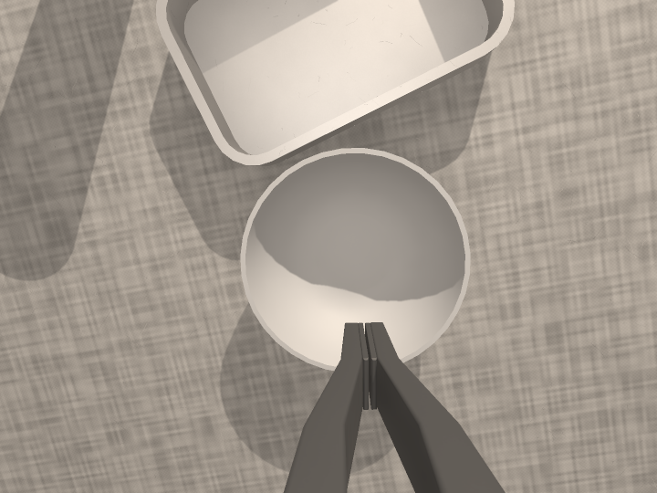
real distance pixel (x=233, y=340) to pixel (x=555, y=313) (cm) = 22.9
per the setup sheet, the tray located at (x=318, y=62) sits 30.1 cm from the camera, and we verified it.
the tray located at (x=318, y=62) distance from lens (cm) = 30.1
